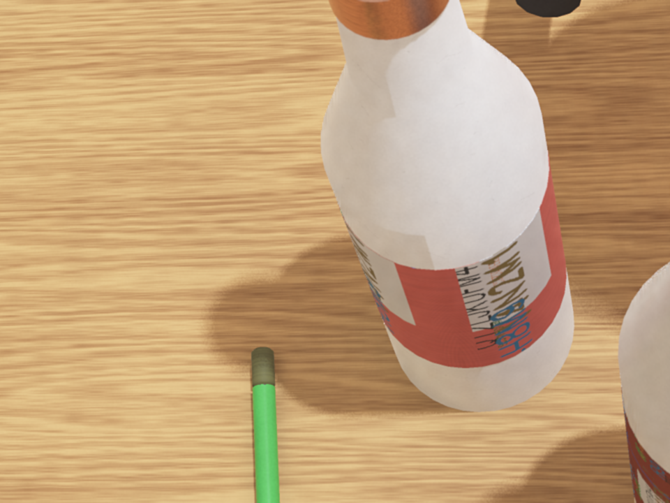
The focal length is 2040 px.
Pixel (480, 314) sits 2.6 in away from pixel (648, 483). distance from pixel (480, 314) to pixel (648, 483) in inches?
2.6 in
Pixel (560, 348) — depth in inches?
Approximately 23.6 in
